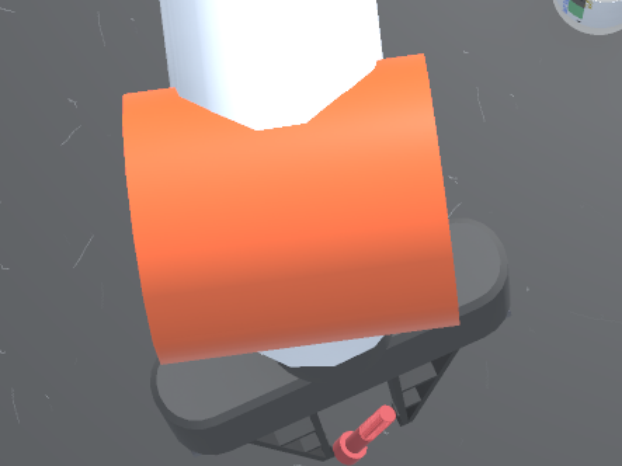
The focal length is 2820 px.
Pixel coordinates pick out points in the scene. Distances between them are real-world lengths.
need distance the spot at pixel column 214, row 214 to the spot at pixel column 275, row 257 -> ~2.2 cm
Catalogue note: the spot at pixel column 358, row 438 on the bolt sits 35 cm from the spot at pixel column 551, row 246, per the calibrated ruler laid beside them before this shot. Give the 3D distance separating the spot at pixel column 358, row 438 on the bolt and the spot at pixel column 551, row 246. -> 35 cm
